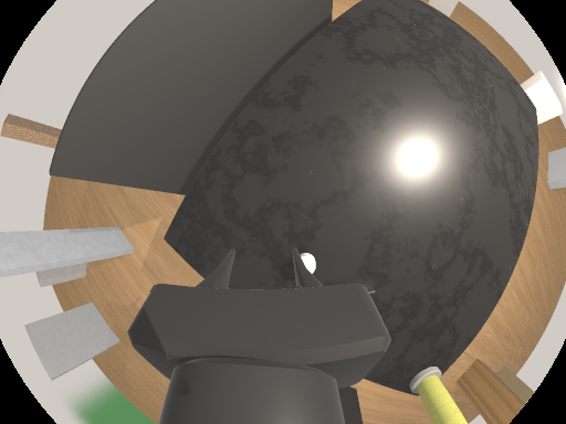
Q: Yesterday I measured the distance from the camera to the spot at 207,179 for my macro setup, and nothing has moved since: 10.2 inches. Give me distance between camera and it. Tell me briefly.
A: The depth of the spot at 207,179 is 10.2 inches.
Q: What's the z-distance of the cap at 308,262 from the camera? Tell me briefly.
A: The depth of the cap at 308,262 is 8.5 inches.
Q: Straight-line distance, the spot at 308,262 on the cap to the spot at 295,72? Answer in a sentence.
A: From the spot at 308,262 on the cap to the spot at 295,72 it is 10.8 inches.
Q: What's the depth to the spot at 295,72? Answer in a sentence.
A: The z-distance from the camera to the spot at 295,72 is 9.5 inches.
